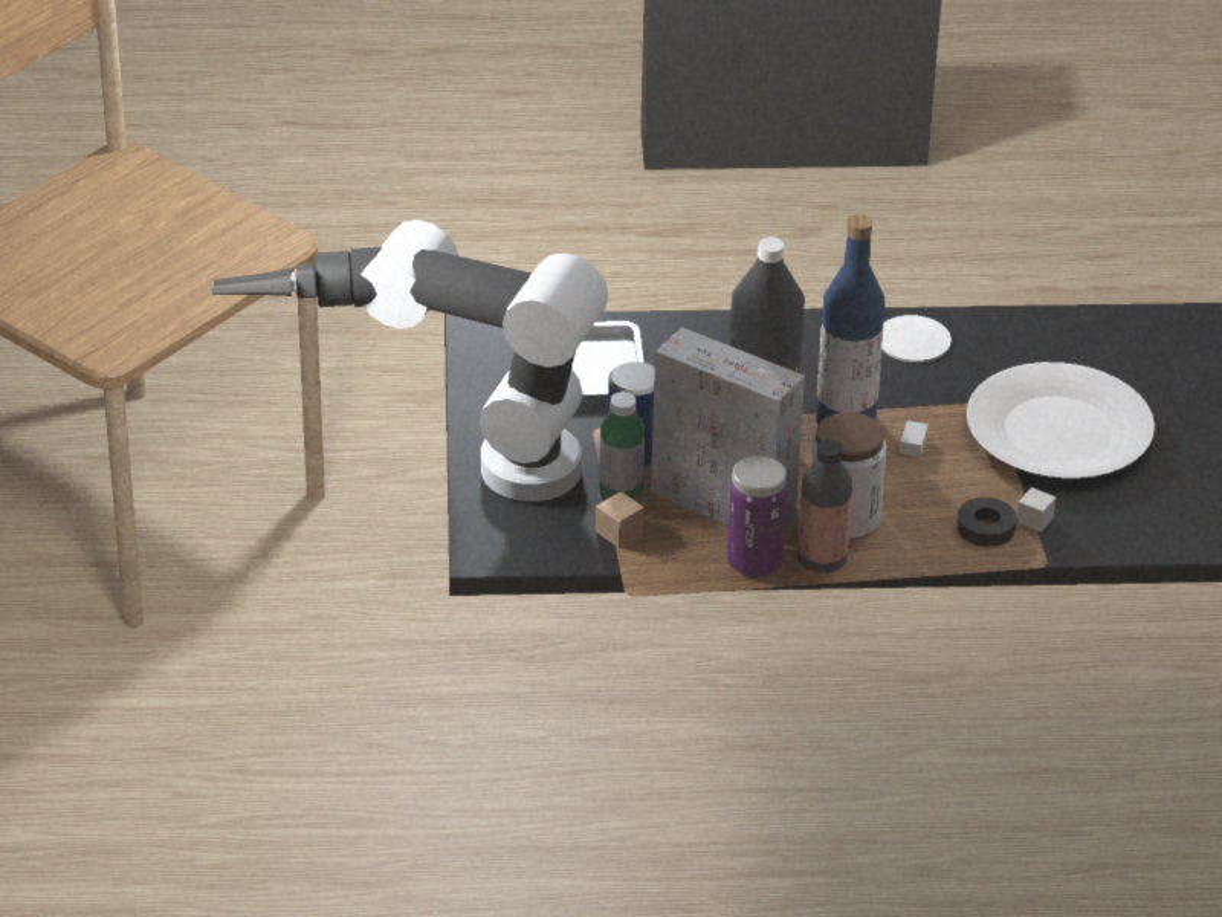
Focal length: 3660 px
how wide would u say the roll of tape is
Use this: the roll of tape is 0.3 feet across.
0.3 feet
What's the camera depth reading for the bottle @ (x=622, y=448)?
19.5 feet
